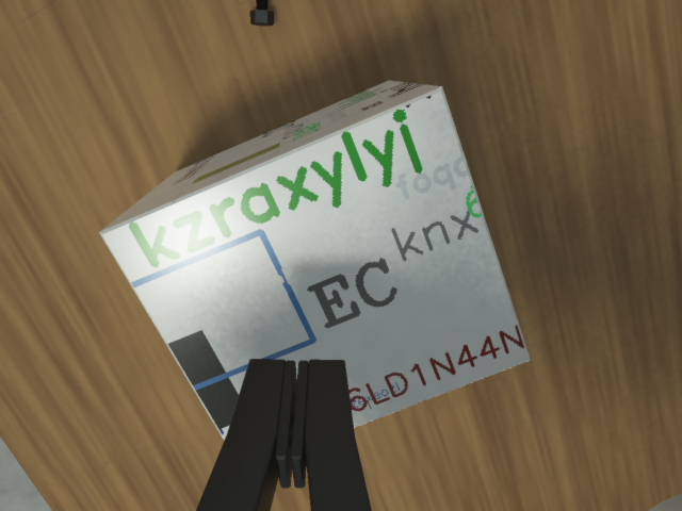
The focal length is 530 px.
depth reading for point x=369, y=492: 28.6 cm
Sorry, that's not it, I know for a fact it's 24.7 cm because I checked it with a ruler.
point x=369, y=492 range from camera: 24.7 cm
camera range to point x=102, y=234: 12 cm
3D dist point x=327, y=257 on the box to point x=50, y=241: 12.8 cm
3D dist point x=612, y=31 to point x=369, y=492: 21.5 cm
